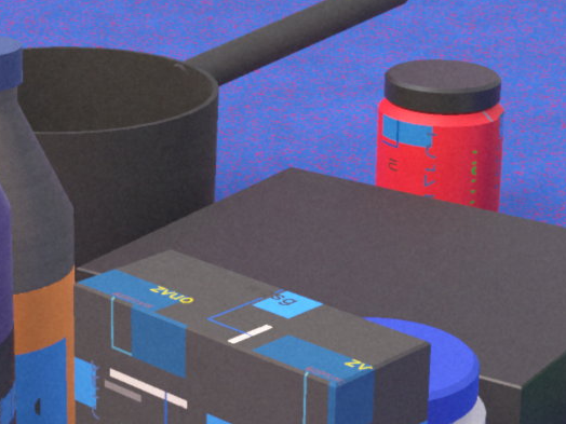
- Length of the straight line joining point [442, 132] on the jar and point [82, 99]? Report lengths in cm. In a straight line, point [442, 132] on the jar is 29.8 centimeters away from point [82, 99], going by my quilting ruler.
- 29.8 centimetres
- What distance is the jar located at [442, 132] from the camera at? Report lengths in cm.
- 143.1 centimetres
